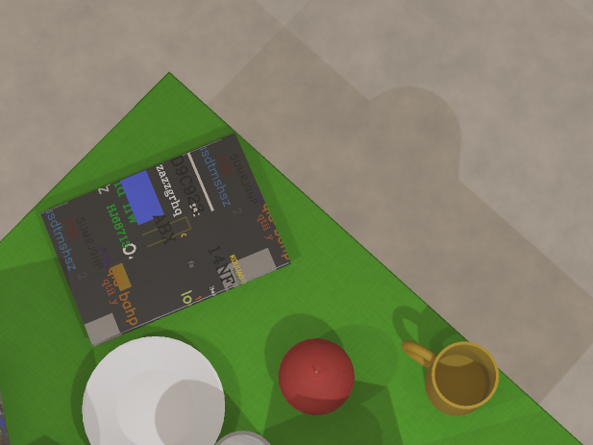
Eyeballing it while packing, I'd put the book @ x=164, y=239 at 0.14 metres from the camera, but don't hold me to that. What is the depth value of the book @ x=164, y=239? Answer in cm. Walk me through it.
Physical span: about 22.4 cm
Opposite edges: (67, 279), (262, 197)
Apparent span = sqrt((262 - 67)^2 + (279 - 197)^2) = 212 px
Focal length: about 1360 px
Distance from the camera = focal length * physical span / apparent span = 1360 * 22.4 / 212 = 143.7 cm
